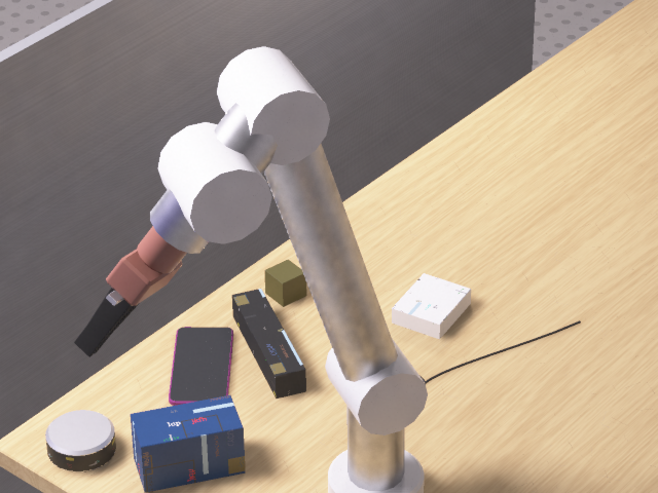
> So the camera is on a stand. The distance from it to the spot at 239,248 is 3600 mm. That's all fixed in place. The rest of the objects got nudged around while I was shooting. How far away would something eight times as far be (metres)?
28.8 meters
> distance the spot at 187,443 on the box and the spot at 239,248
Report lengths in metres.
0.97 meters
